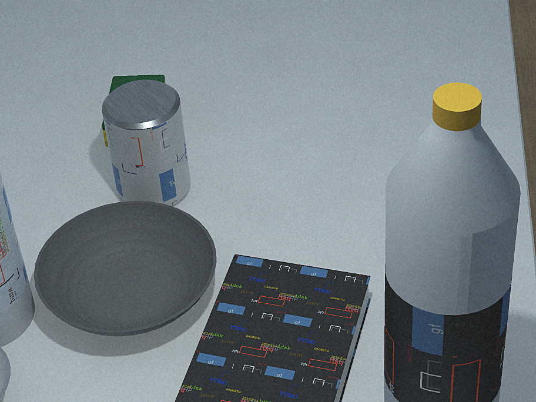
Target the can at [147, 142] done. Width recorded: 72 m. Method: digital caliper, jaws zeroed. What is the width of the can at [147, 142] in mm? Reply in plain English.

That 72 m doesn't fit this picture. I'd estimate 72 millimeters.

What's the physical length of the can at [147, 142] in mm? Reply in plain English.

About 117 millimeters, I think.

